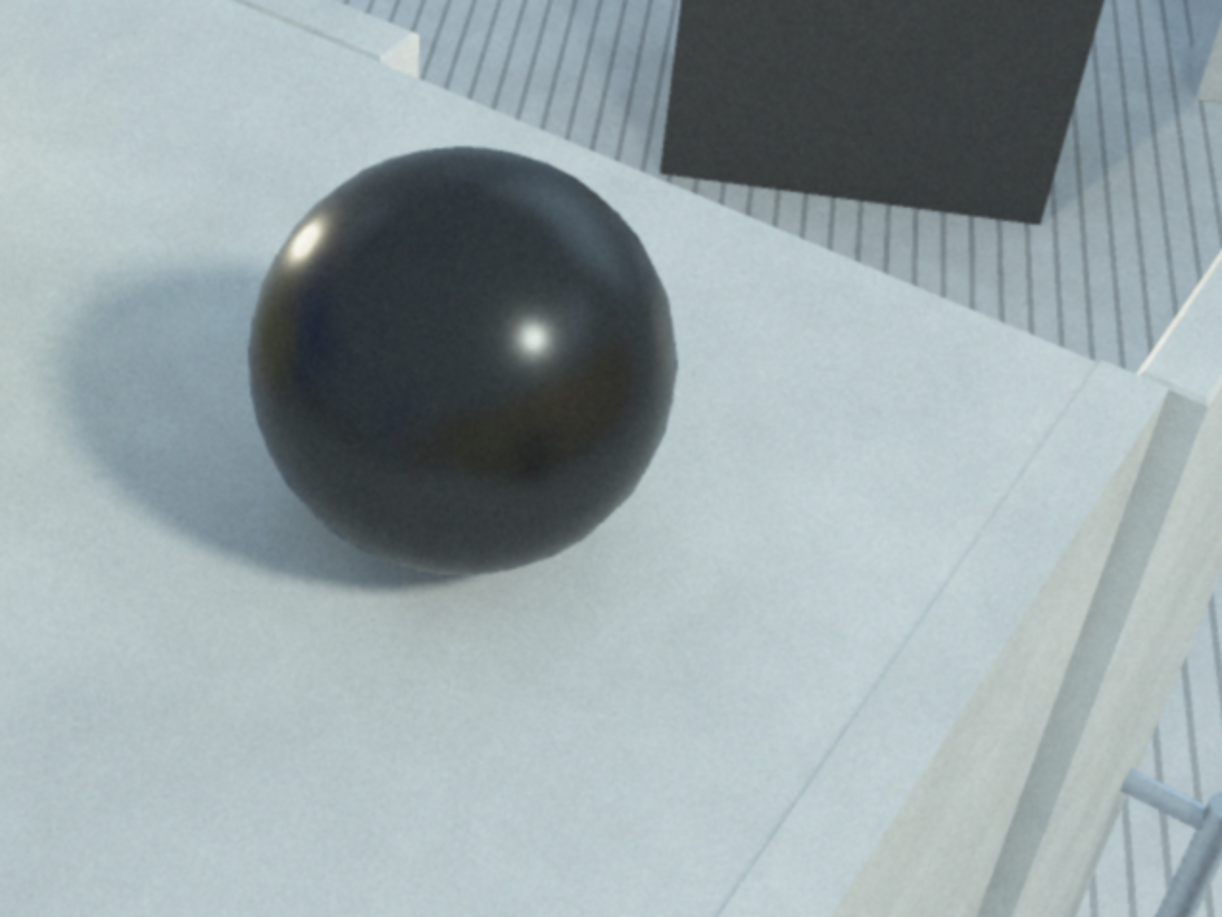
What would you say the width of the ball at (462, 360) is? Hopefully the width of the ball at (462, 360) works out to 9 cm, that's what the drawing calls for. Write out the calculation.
Distance ≈ 30.8 cm
Edges: (252, 319), (670, 402)
Apparent span = sqrt((670 - 252)^2 + (402 - 319)^2) = 426 px
Focal length ≈ 2060 px
True span = distance * apparent span / focal length = 30.8 * 426 / 2060 = 6.4 cm
